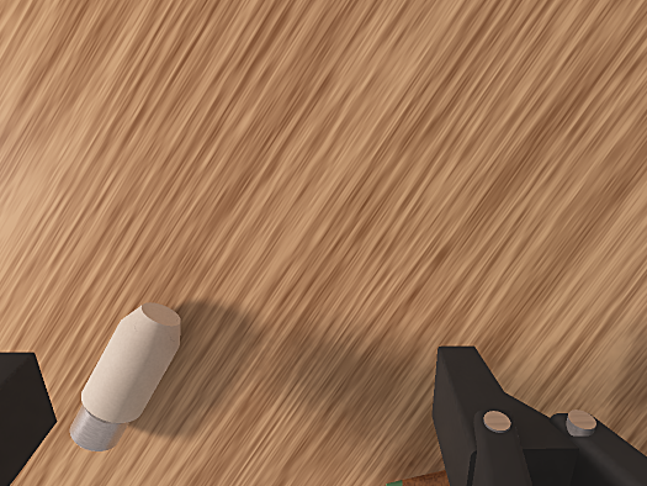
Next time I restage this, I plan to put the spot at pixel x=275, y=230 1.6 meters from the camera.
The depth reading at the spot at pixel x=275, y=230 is 0.14 meters.
